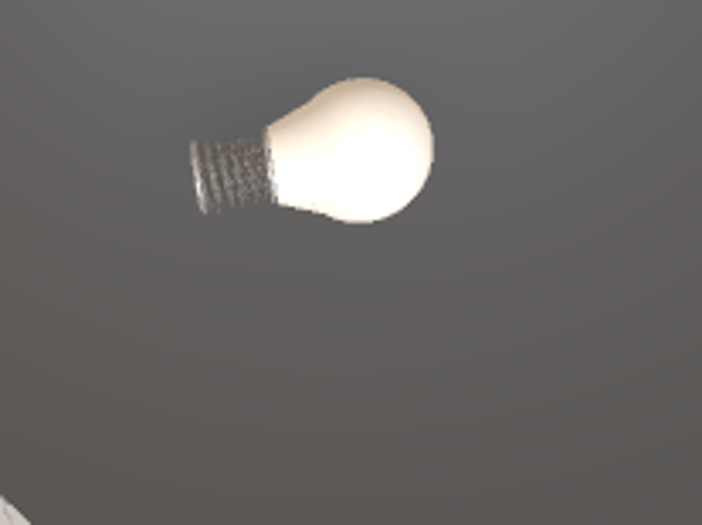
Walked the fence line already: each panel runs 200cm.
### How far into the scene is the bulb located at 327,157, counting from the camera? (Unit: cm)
17.5

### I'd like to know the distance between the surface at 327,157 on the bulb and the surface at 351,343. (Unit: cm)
6.2

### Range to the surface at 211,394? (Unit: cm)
22.8

